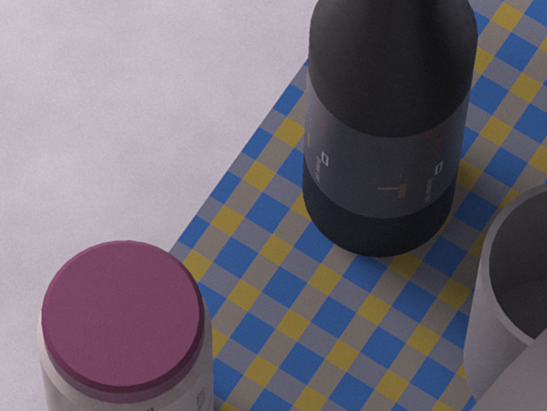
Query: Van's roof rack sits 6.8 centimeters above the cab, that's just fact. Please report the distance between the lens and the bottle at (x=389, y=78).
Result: 113.6 centimeters
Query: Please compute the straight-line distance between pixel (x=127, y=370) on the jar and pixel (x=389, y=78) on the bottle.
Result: 13.6 centimeters
